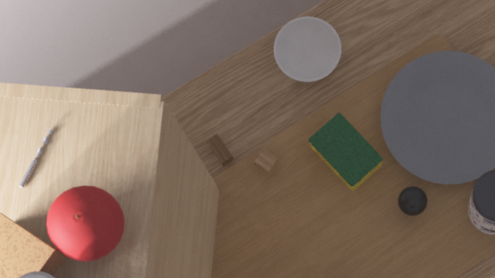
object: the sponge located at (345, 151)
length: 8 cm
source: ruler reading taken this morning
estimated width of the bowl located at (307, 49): 8 cm.
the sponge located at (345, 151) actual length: 8 cm.
